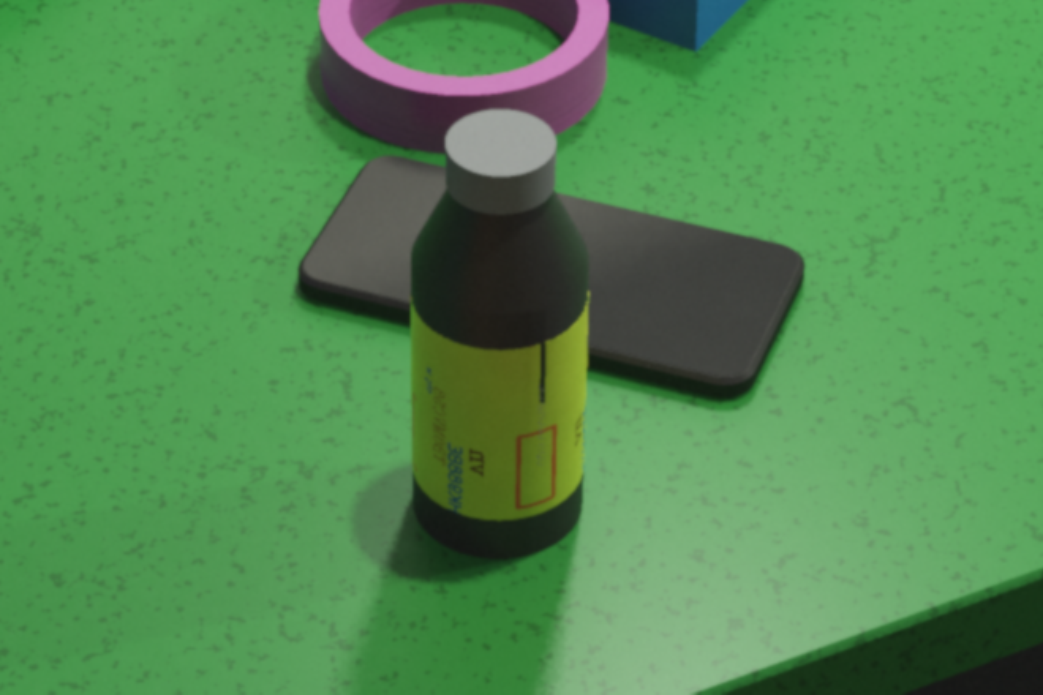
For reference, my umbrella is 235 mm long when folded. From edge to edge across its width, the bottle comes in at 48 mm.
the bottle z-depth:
1075 mm
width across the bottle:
48 mm
